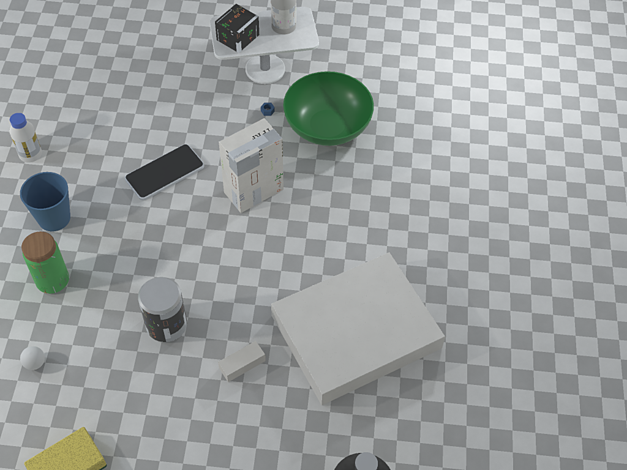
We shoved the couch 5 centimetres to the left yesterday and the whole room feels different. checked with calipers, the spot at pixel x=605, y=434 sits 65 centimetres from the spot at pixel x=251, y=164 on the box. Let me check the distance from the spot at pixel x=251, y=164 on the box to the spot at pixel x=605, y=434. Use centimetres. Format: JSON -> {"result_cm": 65}
